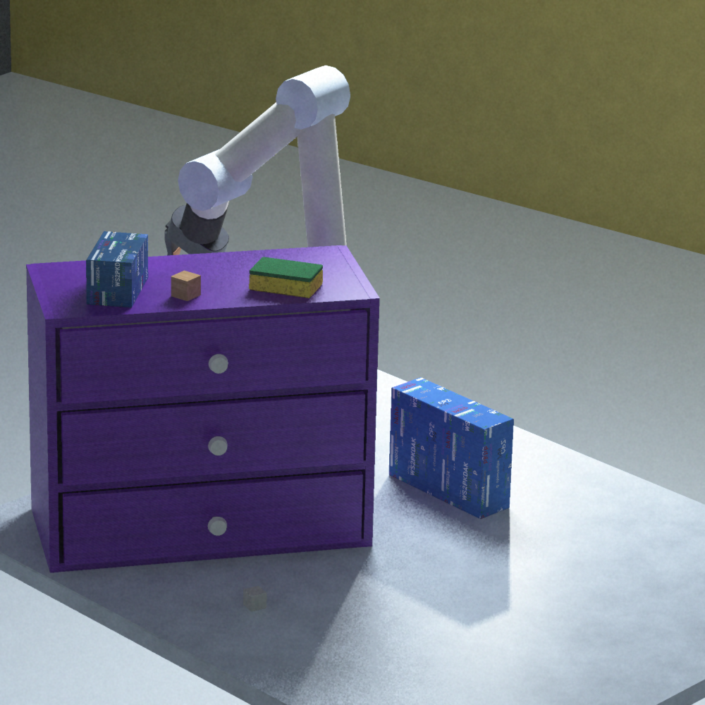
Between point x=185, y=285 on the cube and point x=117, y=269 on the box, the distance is 10 cm.
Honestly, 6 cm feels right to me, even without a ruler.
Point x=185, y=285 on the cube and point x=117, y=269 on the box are 10 cm apart.
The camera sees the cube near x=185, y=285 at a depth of 414 cm.
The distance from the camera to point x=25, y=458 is 655 cm.
